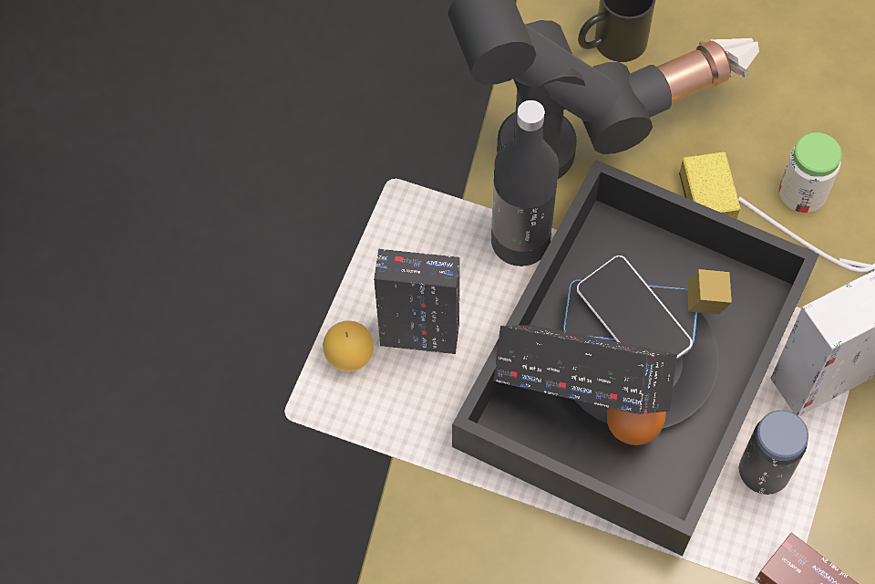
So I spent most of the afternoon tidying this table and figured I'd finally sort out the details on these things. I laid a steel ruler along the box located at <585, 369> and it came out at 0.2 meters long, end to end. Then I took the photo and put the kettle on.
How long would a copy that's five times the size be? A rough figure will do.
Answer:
Going by the figure you gave, it's 1 meter.
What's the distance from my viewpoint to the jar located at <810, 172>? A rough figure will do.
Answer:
The camera is 1.9 meters from the jar located at <810, 172>.
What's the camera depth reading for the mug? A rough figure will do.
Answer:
2 meters.
